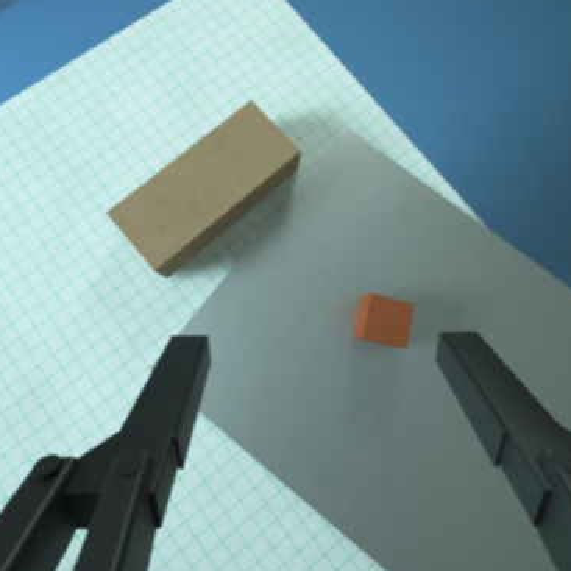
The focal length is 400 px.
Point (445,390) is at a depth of 38.8 centimetres.
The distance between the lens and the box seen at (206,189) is 35.4 centimetres.
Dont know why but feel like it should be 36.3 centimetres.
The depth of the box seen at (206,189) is 35.4 centimetres.
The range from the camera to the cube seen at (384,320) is 35.2 centimetres.
